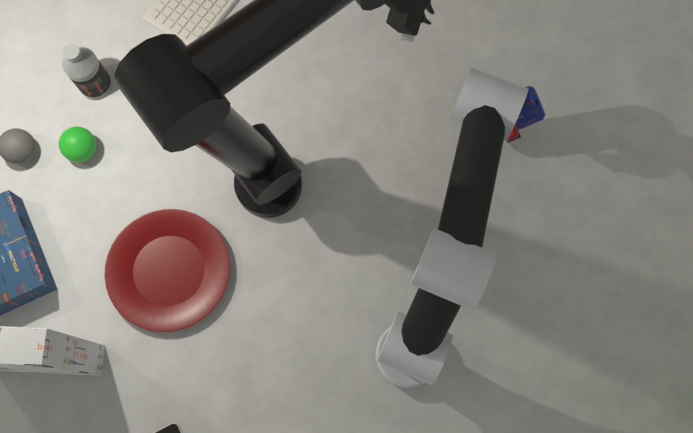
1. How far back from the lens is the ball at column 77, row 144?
1.432 metres
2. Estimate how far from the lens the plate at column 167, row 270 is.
1.435 metres
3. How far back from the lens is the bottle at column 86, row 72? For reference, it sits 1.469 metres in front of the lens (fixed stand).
1.469 metres
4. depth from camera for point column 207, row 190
1.529 metres
